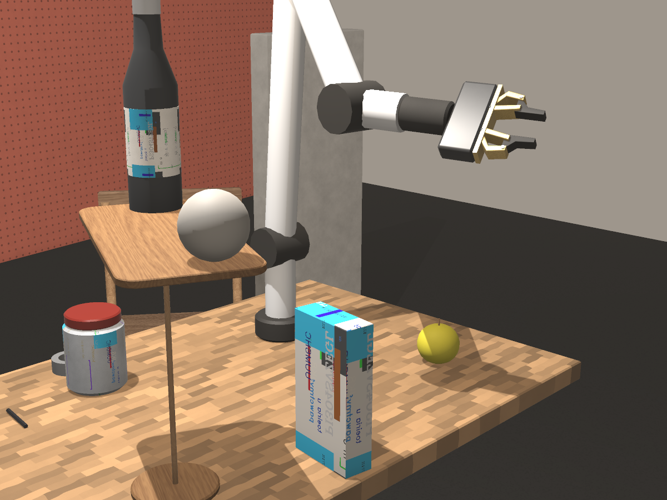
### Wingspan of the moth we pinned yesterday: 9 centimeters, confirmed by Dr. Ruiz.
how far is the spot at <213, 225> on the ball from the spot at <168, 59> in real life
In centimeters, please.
512.6 cm

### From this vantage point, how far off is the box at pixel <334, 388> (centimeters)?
106.5 cm

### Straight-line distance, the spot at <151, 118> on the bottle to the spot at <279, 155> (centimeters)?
39.4 cm

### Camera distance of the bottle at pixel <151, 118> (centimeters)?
103 cm

